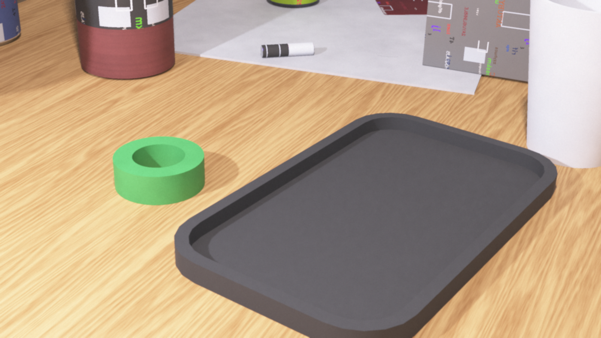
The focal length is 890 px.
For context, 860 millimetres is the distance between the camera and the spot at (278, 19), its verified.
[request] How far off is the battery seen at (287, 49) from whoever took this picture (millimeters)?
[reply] It's 763 millimetres away.
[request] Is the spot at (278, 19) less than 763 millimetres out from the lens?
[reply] no
